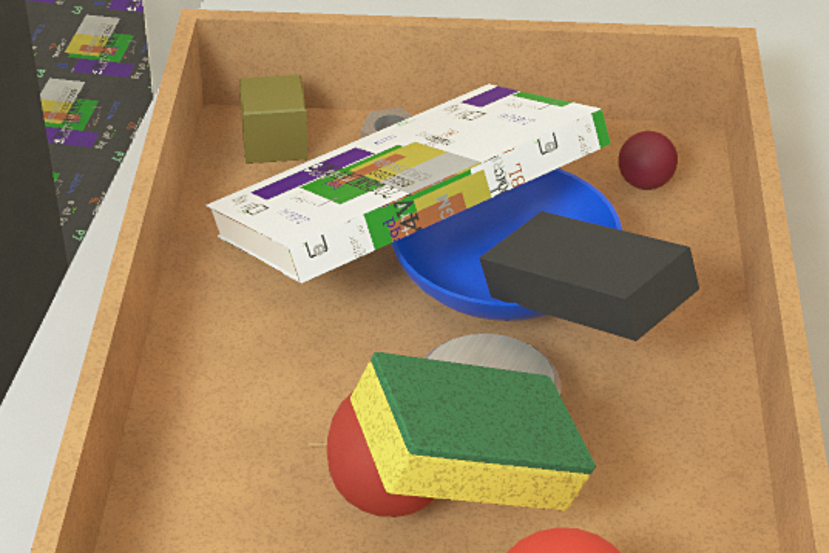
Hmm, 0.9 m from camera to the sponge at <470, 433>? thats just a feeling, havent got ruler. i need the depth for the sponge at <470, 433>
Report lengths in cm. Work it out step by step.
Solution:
True span ≈ 11.7 cm
Edges: (359, 420), (582, 442)
Span in the image = √((582 − 359)² + (442 − 420)²) = 224 px
Focal length ≈ 1720 px
Distance from the camera = focal length × true span / span in the image = 1720 × 11.7 / 224 = 89.8 cm
